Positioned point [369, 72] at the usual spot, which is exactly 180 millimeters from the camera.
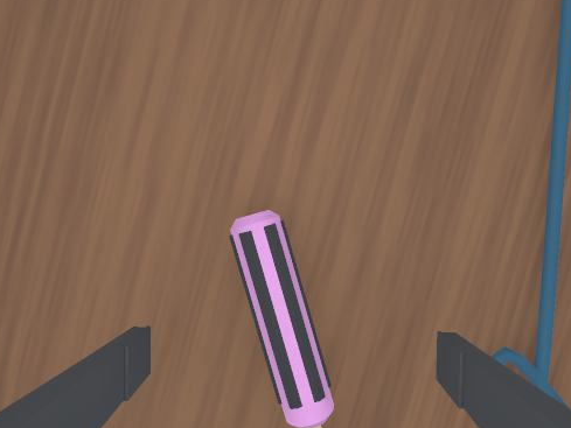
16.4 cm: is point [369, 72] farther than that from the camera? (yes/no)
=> Yes.
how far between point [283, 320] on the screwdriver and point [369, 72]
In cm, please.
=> Straight line: 11.2 cm.
